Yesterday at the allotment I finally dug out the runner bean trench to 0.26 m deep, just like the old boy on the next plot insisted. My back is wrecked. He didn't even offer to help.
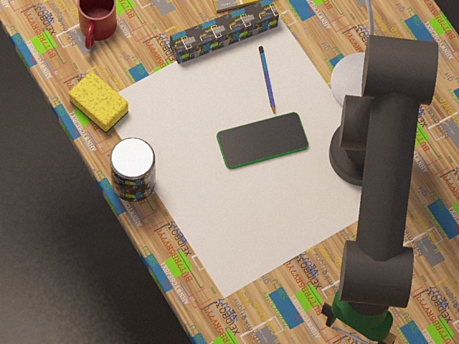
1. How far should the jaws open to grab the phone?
It measures about 0.07 m.
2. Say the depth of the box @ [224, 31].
2.84 m or so.
